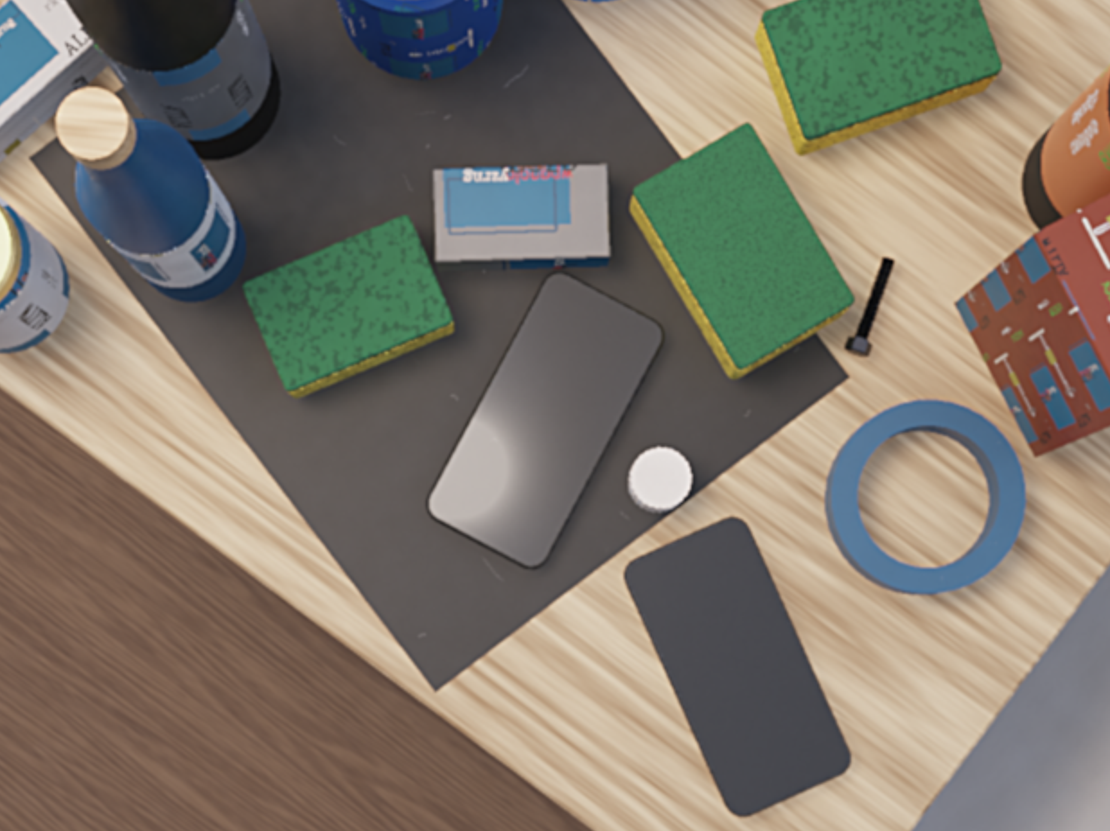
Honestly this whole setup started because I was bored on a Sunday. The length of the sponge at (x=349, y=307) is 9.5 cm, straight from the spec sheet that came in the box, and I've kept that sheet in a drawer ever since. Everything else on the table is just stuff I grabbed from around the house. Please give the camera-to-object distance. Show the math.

True size ≈ 9.5 cm (your figure)
Edges: (267, 342), (432, 271)
Size in the image = √((432 - 267)² + (342 - 271)²) = 180 px
Focal length ≈ 1850 px
Depth = focal length × true size / size in the image = 1850 × 9.5 / 180 = 97.6 cm
